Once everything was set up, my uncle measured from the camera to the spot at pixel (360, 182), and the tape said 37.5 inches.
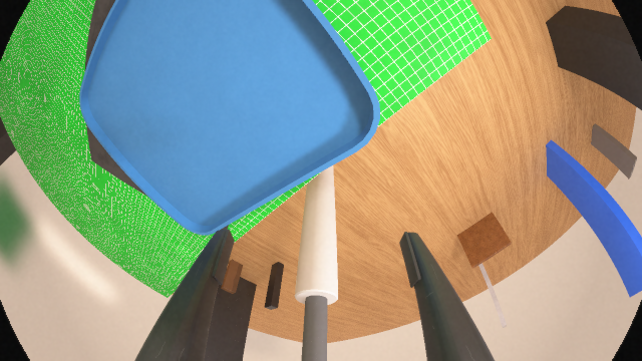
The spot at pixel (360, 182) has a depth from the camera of 37.5 inches.
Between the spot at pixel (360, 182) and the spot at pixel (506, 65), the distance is 34.6 inches.
